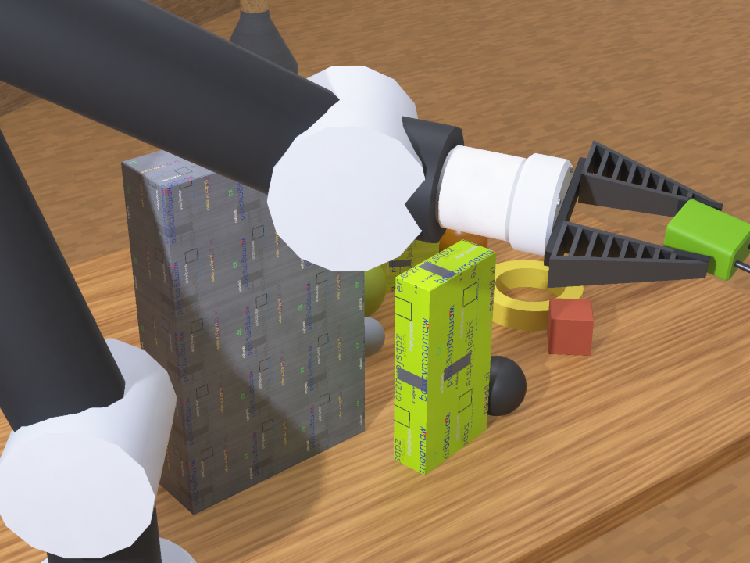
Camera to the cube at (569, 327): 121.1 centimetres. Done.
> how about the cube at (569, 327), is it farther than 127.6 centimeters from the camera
No
